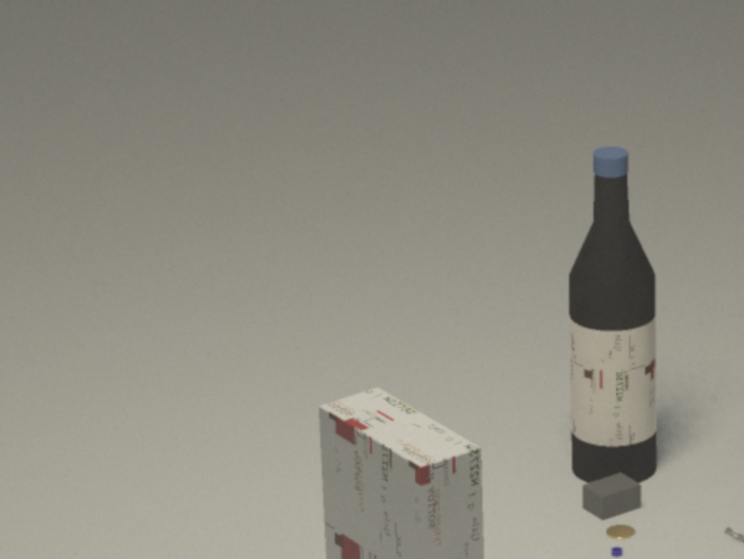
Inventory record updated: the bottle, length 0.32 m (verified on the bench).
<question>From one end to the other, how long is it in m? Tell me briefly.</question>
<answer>It's 0.32 m.</answer>
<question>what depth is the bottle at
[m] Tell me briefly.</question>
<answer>3.56 m from the camera.</answer>
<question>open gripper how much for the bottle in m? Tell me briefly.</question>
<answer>0.08 m wide.</answer>
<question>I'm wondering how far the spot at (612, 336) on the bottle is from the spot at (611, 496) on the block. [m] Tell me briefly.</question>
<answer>I get 0.15 m.</answer>
